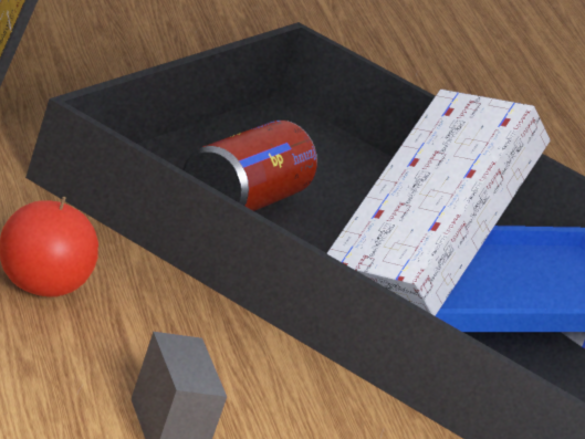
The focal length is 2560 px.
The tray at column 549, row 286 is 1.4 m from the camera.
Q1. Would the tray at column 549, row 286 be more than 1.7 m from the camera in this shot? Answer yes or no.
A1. no

